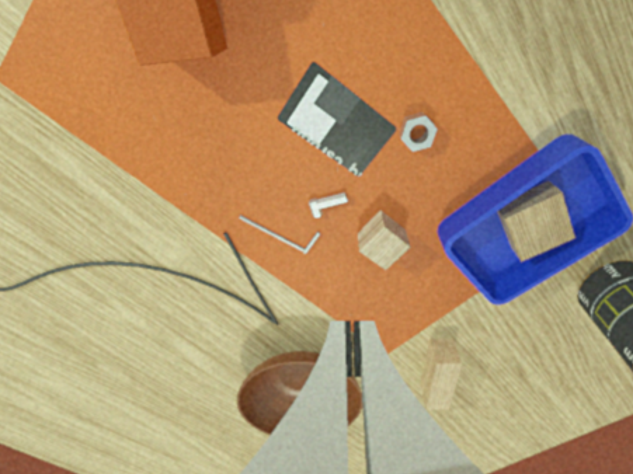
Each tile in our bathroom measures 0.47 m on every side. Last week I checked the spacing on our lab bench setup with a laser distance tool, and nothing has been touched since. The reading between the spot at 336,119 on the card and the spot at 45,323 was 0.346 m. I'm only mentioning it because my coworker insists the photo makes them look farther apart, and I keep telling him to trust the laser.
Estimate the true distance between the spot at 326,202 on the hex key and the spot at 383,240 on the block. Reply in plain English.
I get 0.056 m.

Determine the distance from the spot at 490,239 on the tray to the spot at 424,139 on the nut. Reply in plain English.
0.115 m

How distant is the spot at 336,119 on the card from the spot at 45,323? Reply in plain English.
The stated value is 0.346 m.

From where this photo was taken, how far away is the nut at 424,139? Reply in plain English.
It's 0.291 m away.

